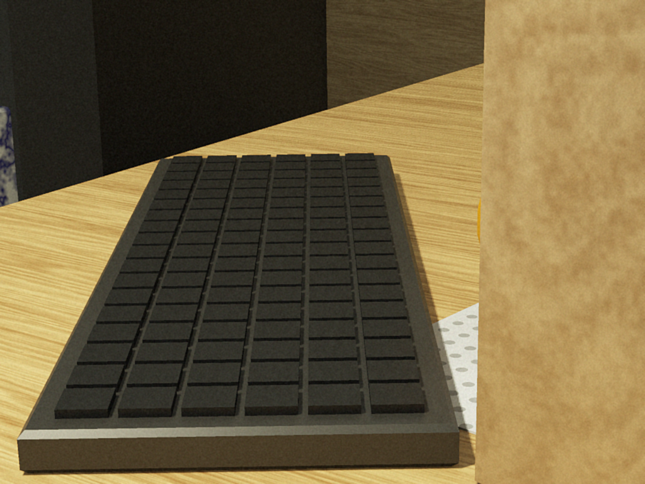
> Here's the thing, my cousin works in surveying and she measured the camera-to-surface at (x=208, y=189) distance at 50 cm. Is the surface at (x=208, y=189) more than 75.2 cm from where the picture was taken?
no
